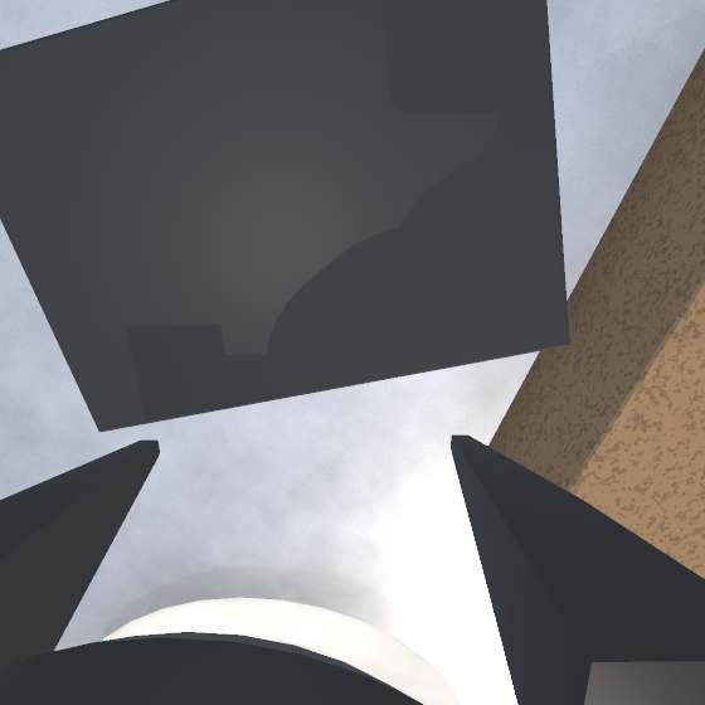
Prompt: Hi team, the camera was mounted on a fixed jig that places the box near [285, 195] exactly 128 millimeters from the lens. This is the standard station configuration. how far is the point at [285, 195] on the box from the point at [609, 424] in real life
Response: It comes to 132 millimeters.

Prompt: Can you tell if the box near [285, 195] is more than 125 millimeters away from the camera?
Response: Yep

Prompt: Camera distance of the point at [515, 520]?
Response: The camera is 89 millimeters from the point at [515, 520].

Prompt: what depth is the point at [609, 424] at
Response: The camera is 166 millimeters from the point at [609, 424].

